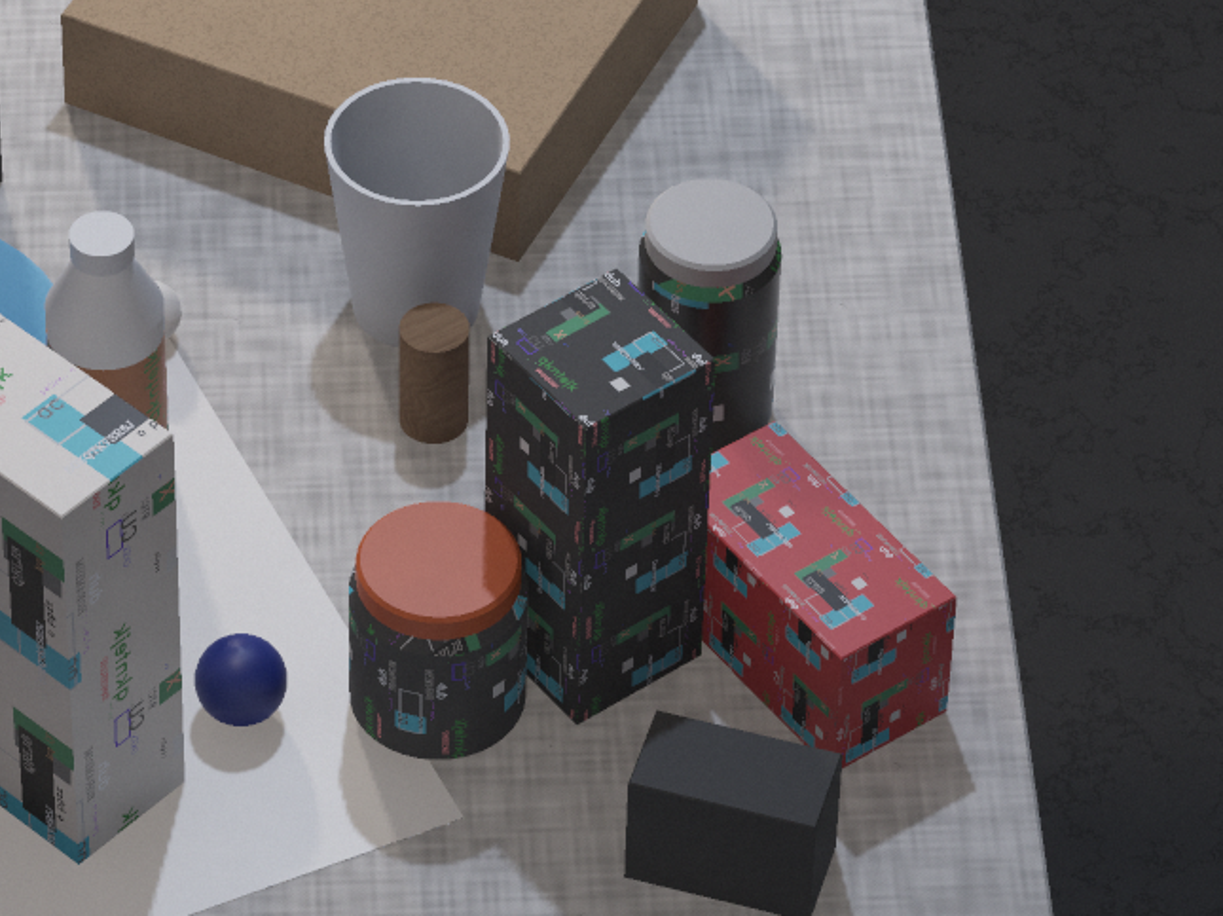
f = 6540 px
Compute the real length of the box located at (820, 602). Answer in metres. 0.14m
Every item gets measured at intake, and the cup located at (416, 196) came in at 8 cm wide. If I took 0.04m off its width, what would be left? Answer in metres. 0.04m
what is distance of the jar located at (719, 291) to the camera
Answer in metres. 3.06m
